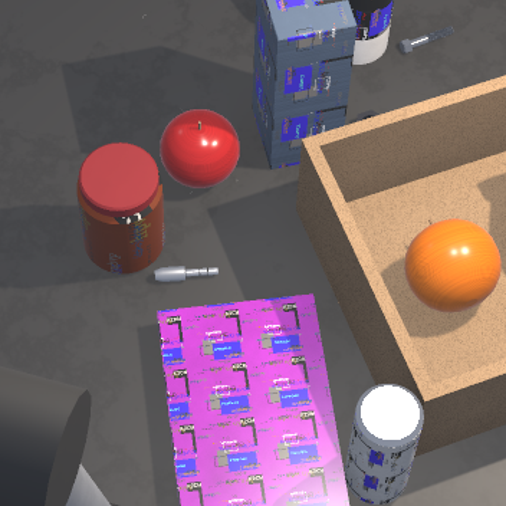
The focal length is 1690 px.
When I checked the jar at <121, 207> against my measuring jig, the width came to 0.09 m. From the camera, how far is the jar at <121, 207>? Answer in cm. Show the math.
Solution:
Actual size ≈ 9.0 cm (given)
Endpoints: (79, 211), (162, 205)
Size in pixels = √((162 - 79)² + (211 - 205)²) = 83 px
Distance from the camera = focal length · actual size / size in pixels = 1690 · 9.0 / 83 = 183.3 cm
